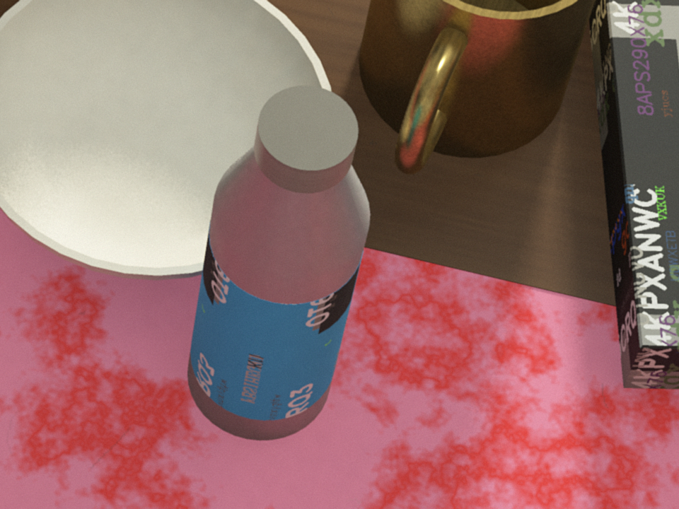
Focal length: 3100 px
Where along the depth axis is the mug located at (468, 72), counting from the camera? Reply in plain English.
Approximately 41.9 in.
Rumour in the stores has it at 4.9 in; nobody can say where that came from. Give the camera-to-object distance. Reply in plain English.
41.9 in.
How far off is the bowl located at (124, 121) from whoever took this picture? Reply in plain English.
Maybe 43.2 in.
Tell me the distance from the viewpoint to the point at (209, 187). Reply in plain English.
That's 42.8 in.
